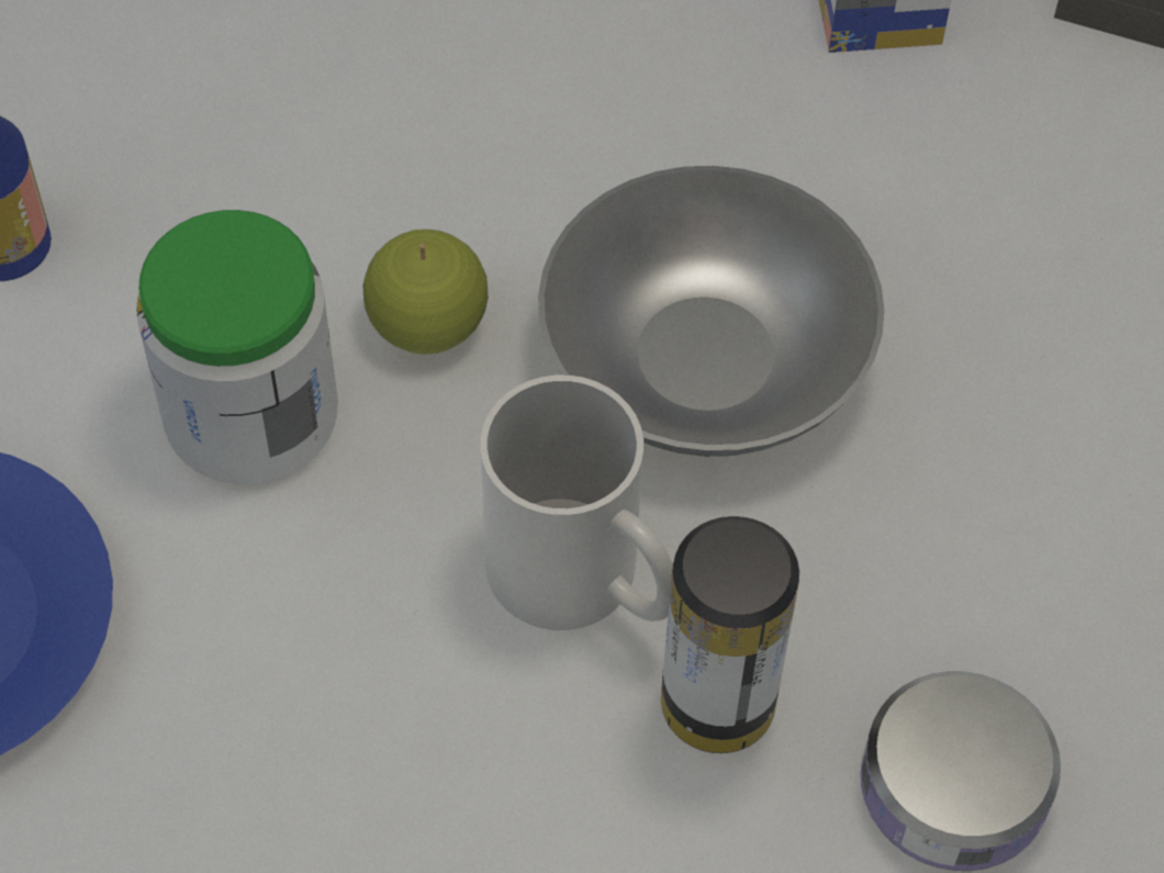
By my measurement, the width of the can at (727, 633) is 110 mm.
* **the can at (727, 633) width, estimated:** 110 mm.
